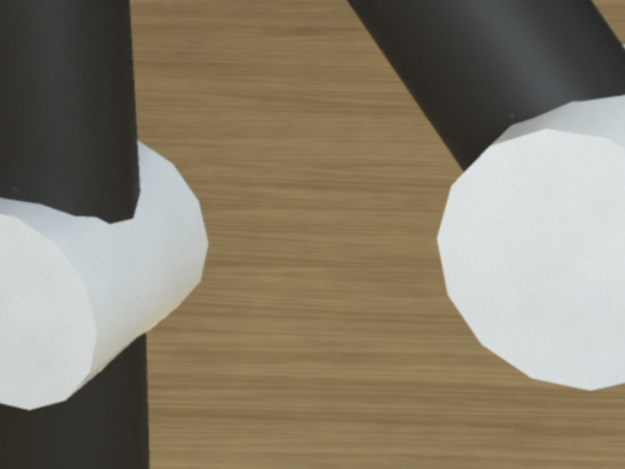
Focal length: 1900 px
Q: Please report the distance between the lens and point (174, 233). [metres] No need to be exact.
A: 0.57 metres.
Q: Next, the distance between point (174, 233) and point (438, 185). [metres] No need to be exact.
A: 0.59 metres.
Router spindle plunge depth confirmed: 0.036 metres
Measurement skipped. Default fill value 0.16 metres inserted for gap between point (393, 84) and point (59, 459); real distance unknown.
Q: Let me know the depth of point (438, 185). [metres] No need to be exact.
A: 1.15 metres.
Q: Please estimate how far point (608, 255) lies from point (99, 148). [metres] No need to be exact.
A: 0.18 metres.
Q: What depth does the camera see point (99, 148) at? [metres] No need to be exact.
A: 0.54 metres.
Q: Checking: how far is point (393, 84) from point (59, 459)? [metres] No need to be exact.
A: 0.77 metres.
